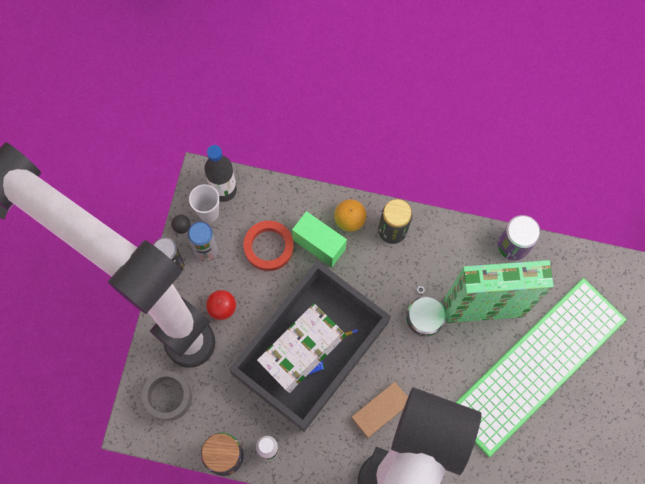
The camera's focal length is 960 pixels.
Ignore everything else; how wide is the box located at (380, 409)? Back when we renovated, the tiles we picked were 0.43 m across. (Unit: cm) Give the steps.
Depth ~ 204.4 cm
Edge pixels: (372, 399), (389, 420)
Span in pixels = sqrt((389 - 372)**2 + (420 - 399)**2) = 27 px
Actual span = depth * span in pixels / focal length = 204.4 * 27 / 960 = 5.7 cm
